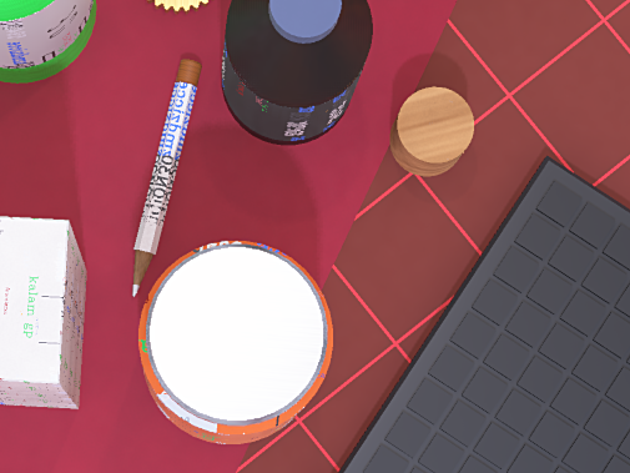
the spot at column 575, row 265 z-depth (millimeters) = 1238
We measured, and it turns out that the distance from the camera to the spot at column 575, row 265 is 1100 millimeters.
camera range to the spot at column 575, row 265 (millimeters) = 1100
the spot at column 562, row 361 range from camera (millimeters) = 1095
